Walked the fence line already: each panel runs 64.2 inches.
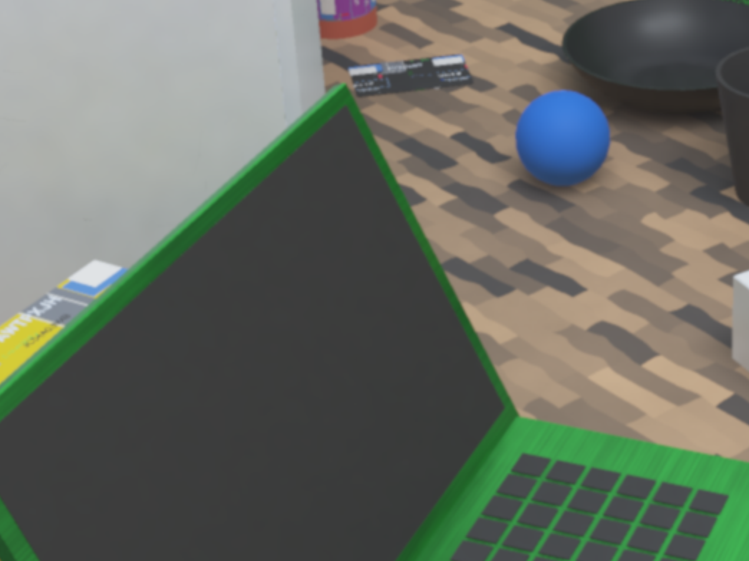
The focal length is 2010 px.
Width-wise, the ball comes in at 2.4 inches.
